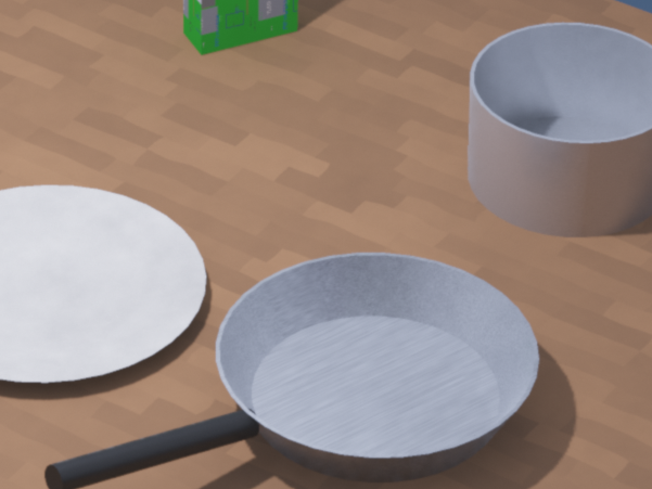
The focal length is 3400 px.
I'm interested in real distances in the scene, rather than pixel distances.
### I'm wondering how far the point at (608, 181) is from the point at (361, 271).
0.22 m.

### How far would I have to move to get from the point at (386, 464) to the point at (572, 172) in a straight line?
0.35 m.

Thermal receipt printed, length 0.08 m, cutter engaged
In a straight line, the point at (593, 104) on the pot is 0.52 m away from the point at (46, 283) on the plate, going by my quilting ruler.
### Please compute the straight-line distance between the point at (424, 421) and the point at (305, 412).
0.09 m.

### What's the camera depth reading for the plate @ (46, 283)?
2.76 m.

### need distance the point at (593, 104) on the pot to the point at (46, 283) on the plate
0.52 m.

